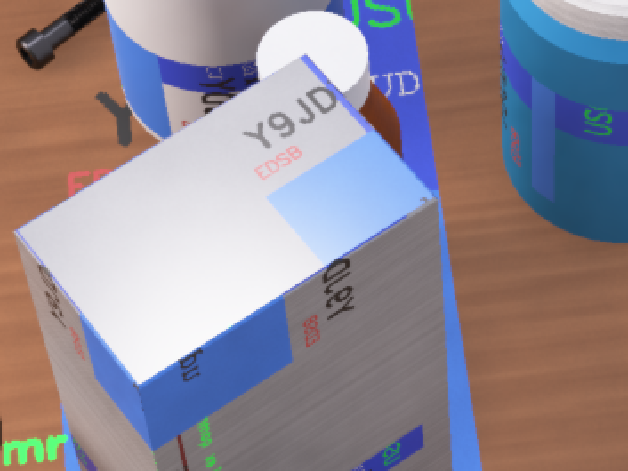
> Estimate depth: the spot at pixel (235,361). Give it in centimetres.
The camera sees the spot at pixel (235,361) at a depth of 69.7 cm.
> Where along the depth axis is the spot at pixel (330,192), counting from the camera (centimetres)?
The camera is separated from the spot at pixel (330,192) by 70.3 cm.
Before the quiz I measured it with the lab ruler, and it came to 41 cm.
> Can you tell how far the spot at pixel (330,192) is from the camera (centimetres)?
In camera coordinates, the spot at pixel (330,192) has a depth of 41 cm.
